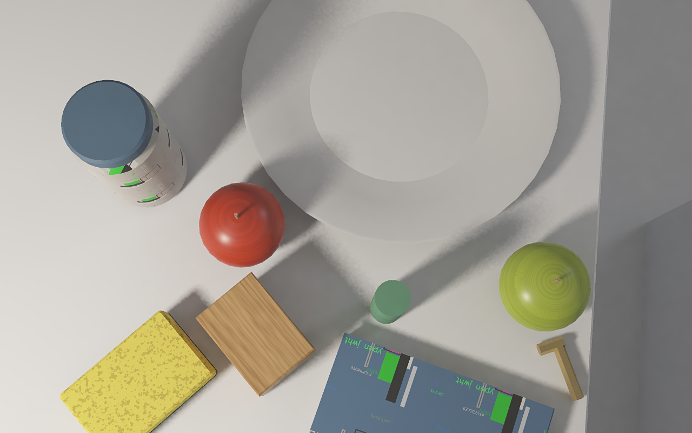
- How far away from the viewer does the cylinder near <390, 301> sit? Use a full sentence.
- The distance from the camera to the cylinder near <390, 301> is 56.8 cm.
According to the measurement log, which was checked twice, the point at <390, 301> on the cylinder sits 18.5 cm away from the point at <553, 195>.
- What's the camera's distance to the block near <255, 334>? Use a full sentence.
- The camera depth at the block near <255, 334> is 59.5 cm.
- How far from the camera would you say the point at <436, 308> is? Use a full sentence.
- Measured from the camera, the point at <436, 308> is 64.5 cm away.
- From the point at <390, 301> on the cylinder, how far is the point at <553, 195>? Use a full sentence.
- The straight-line distance between the point at <390, 301> on the cylinder and the point at <553, 195> is 18.5 cm.
